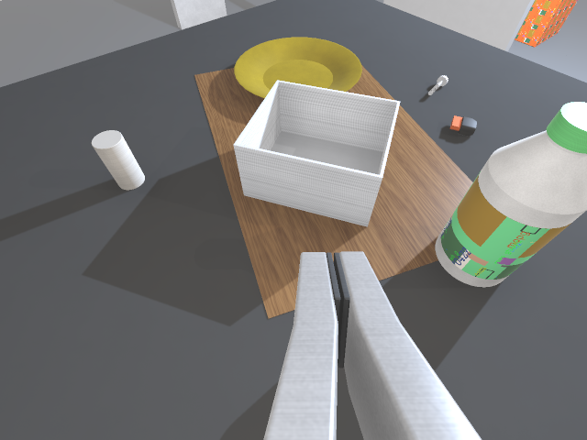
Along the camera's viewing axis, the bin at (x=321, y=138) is 39 cm out.
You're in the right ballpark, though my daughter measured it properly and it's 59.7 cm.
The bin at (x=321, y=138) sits 59.7 cm from the camera.
